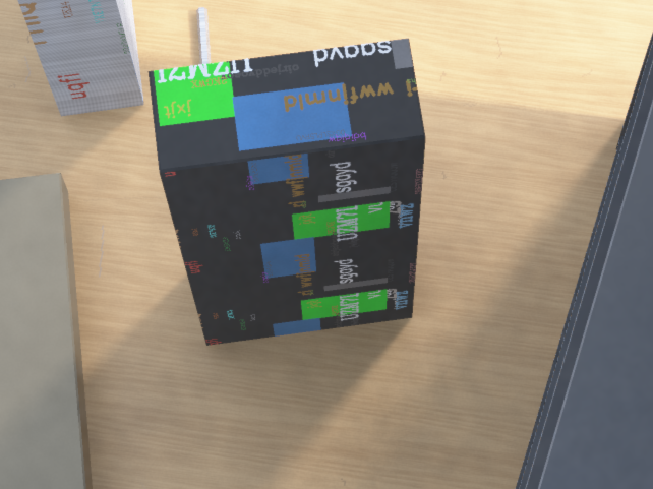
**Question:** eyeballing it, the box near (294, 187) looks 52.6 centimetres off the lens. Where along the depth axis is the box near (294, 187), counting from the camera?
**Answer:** I'd say 62.8 centimetres.

